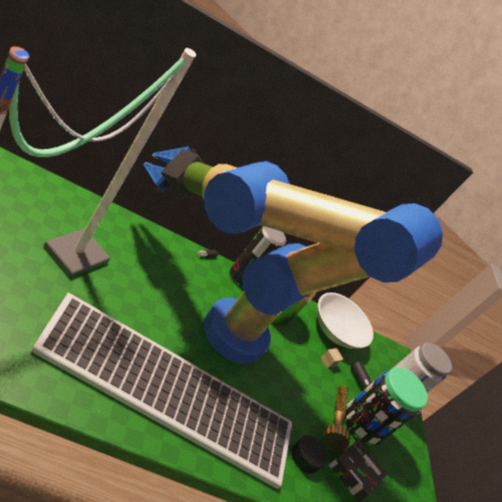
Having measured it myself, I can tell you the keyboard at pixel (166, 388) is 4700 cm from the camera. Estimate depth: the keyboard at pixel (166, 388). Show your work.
4700 cm can't be right, so I'll go by the picture.
Actual size ~ 42.9 cm
Edge pixels: (49, 322), (286, 457)
Apparent size = sqrt((286 - 49)**2 + (457 - 322)**2) = 273 px
Focal length ~ 680 px
Distance = focal length * actual size / apparent size = 680 * 42.9 / 273 = 106.9 cm
